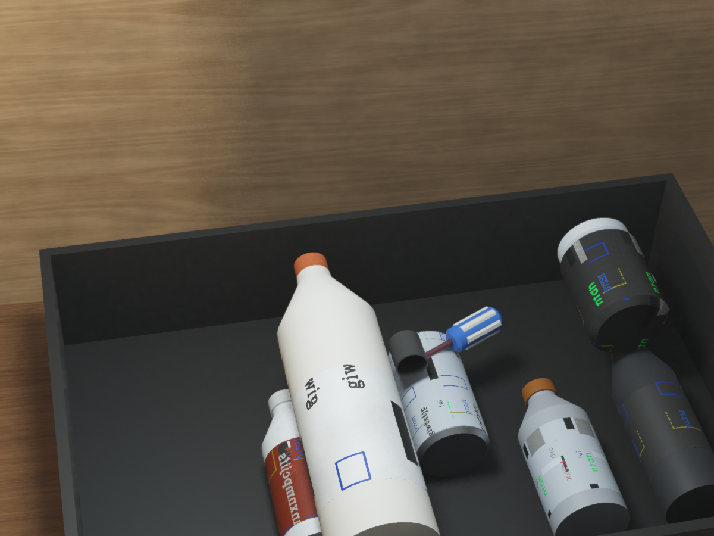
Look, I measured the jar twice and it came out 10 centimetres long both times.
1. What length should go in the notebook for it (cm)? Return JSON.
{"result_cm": 10}
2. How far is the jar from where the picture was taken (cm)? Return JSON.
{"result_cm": 105}
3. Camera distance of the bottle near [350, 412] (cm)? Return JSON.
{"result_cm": 94}
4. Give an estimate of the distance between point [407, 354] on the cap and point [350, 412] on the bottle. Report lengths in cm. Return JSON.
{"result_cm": 10}
